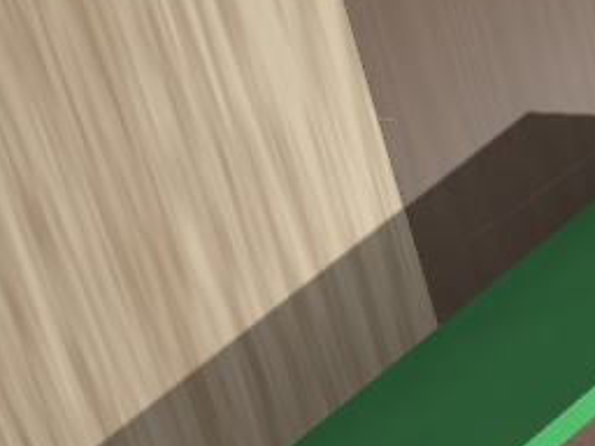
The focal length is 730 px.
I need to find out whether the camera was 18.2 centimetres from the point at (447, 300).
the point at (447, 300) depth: 24.1 centimetres
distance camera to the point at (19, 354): 21.2 centimetres
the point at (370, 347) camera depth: 23.6 centimetres
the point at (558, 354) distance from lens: 17.7 centimetres
